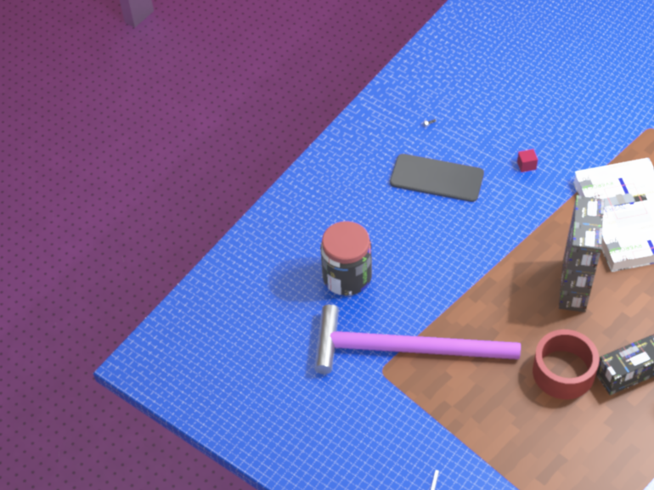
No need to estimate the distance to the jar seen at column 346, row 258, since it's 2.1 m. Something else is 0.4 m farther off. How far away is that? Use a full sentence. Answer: It works out to 2.5 m.
